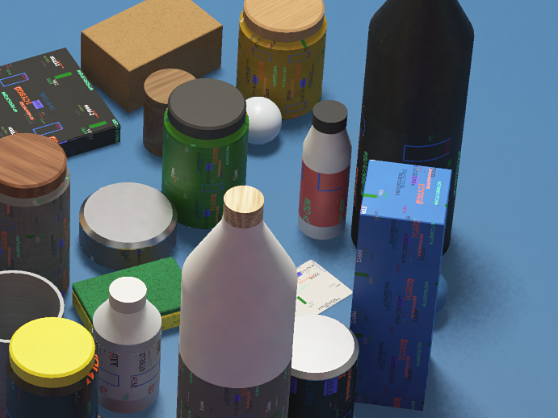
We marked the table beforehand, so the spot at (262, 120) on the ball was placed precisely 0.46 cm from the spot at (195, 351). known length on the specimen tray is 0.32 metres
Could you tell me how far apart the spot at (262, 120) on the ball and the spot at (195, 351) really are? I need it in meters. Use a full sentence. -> I think there's been a mix-up: it looks like 0.46 metres, not 0.46 cm.
